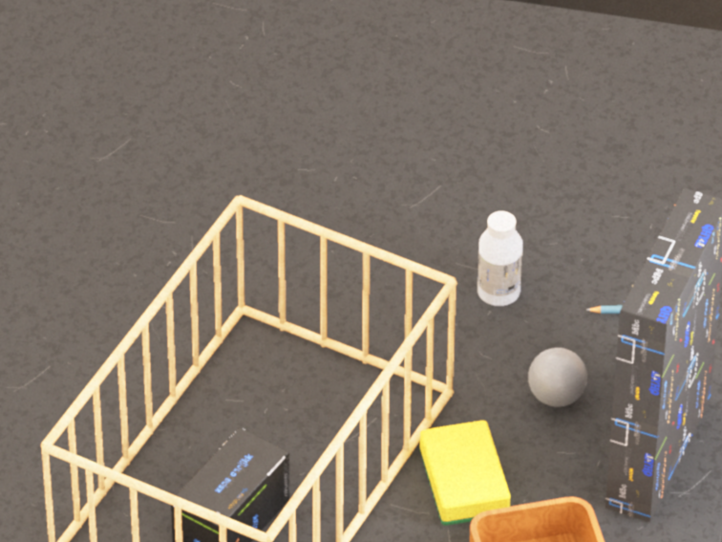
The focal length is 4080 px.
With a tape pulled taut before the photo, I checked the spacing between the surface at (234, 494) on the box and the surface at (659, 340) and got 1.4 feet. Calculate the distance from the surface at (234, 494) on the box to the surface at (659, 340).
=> 1.4 feet
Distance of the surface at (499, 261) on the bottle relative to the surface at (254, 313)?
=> 0.8 feet
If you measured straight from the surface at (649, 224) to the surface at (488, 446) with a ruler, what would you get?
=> 1.2 feet
